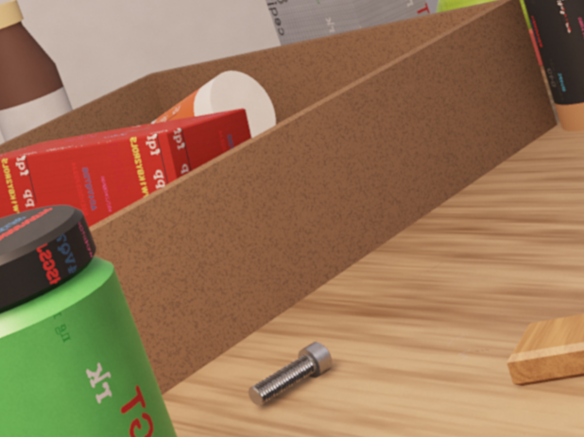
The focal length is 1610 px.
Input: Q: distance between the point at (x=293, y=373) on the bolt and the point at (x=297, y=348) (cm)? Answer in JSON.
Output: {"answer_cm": 5.1}
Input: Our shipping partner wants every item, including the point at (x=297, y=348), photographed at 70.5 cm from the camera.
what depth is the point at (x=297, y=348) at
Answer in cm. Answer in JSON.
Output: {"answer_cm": 66.2}
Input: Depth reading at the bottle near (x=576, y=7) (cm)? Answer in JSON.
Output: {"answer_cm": 83.1}
